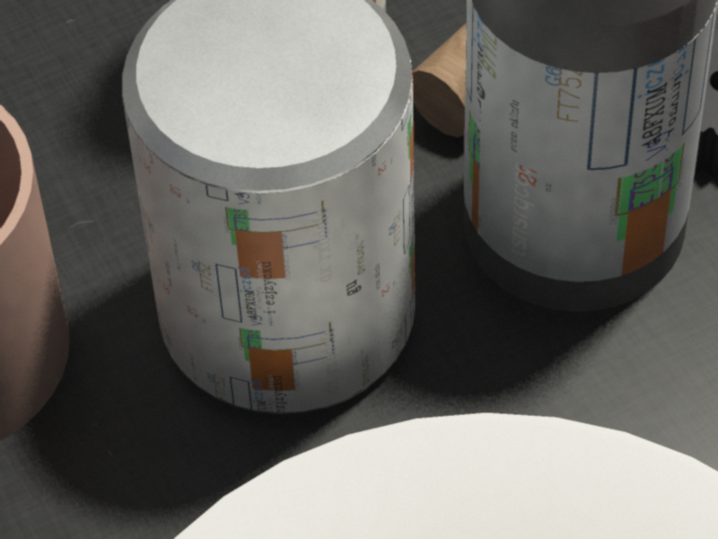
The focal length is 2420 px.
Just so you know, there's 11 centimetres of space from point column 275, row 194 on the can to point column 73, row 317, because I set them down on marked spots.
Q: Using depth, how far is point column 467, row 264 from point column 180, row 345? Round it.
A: 8 centimetres
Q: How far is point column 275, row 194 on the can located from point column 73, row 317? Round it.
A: 11 centimetres
